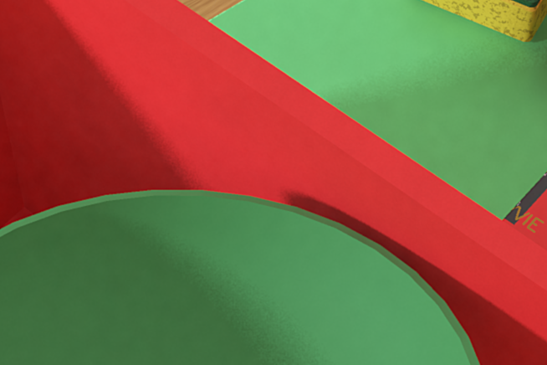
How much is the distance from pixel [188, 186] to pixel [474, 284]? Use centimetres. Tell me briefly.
15 centimeters

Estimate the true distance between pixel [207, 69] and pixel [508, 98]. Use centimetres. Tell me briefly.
Estimated: 29.2 centimeters.

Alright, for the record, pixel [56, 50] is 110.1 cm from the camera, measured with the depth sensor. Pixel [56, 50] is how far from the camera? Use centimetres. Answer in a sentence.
The stated value is 110.1 centimeters.

